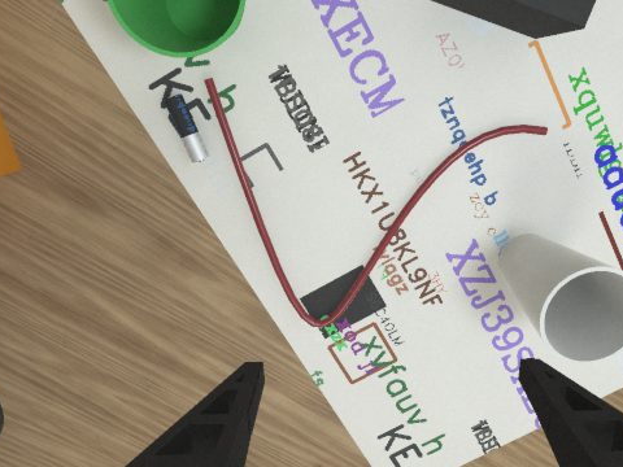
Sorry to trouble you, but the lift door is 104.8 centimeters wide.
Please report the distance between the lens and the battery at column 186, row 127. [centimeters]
38 cm
